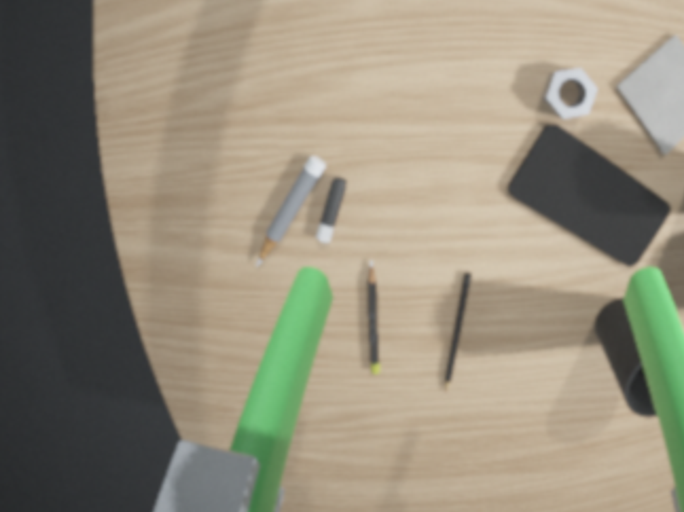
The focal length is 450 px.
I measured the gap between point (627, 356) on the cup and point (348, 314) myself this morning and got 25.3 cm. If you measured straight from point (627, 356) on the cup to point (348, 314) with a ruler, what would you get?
25.3 cm
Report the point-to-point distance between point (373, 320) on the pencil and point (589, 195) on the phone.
about 22.6 cm
